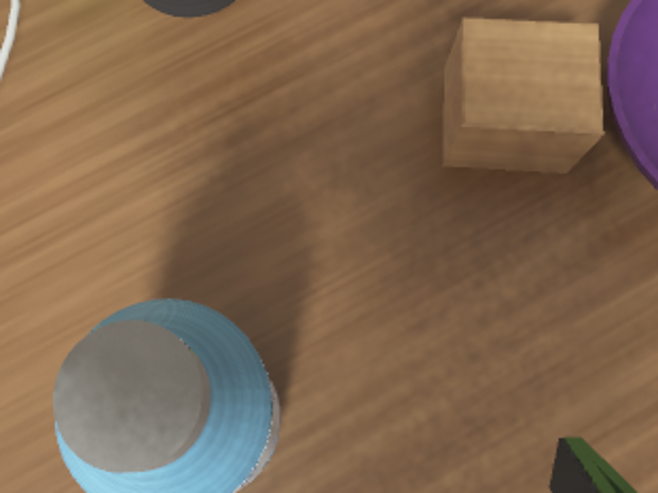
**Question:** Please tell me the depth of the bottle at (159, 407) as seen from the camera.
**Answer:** The bottle at (159, 407) sits about 133 millimetres away.

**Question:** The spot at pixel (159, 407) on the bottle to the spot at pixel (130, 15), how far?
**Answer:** Somewhere around 208 millimetres.

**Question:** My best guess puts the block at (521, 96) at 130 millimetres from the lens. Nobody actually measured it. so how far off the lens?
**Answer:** About 242 millimetres.

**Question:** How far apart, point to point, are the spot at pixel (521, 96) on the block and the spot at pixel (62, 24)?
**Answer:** I'd say 189 millimetres.

